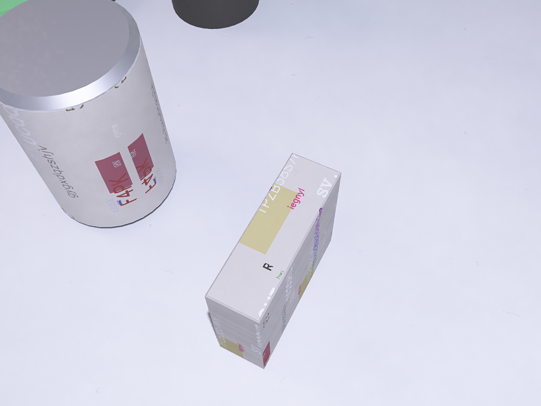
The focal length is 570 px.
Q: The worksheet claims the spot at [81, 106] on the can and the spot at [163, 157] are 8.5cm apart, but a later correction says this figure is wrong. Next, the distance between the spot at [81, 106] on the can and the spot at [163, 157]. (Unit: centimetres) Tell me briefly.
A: Straight-line distance, the spot at [81, 106] on the can to the spot at [163, 157]: 7.7cm.
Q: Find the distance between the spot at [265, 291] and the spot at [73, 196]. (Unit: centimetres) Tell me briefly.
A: A string stretched from the spot at [265, 291] to the spot at [73, 196] would measure 12.7cm.
